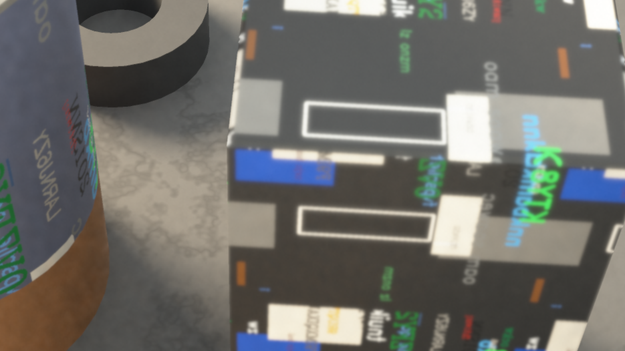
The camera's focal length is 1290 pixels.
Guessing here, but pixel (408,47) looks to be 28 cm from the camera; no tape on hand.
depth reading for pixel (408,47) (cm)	21.4
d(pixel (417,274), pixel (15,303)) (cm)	14.5
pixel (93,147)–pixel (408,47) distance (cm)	14.8
